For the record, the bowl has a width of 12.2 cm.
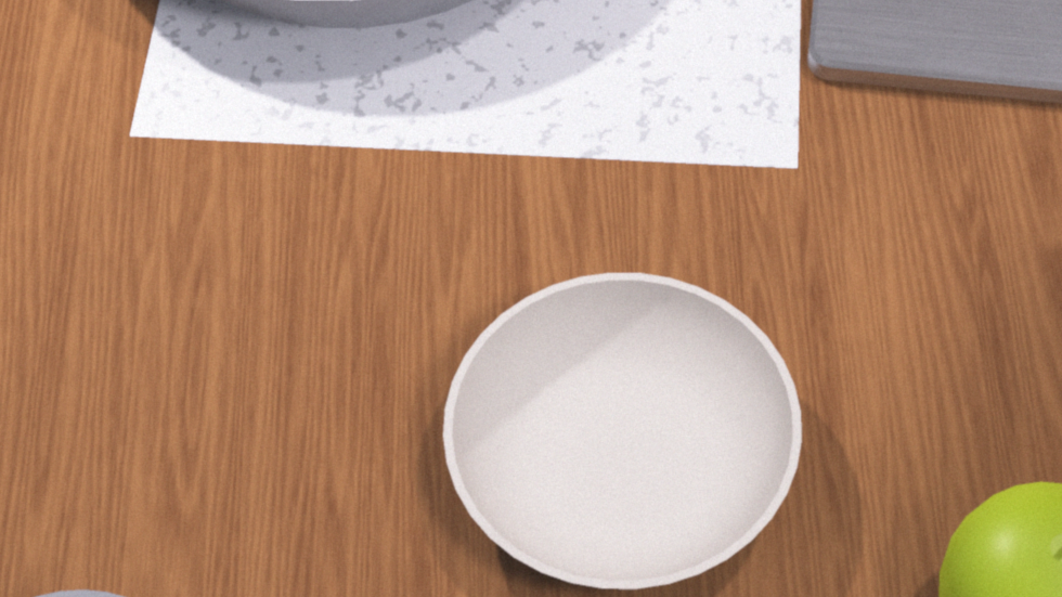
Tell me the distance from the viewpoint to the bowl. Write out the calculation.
Actual size = 12.2 cm (as stated)
Opposite edges: (443, 430), (800, 430)
Size in the image = 800 - 443 = 357 px
Focal length ≈ 1940 px
Depth = focal length × actual size / size in the image = 1940 × 12.2 / 357 = 66.3 cm
